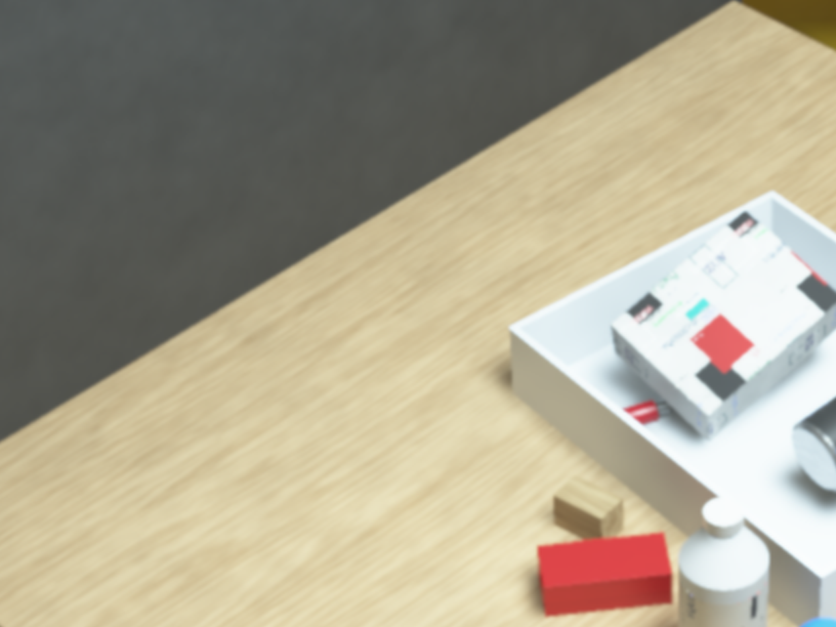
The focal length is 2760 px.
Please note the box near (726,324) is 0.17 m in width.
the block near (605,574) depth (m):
2.24
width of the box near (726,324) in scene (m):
0.17
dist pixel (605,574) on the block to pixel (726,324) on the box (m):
0.28
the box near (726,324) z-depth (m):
2.38
